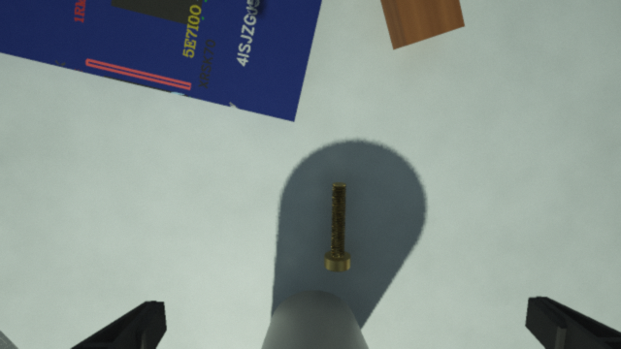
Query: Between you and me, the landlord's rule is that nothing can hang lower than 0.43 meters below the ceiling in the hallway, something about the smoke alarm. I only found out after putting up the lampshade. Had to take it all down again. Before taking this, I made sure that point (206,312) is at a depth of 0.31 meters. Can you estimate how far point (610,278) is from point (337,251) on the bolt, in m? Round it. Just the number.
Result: 0.22
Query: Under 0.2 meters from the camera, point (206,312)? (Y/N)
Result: N
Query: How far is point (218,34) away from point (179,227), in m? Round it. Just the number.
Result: 0.14
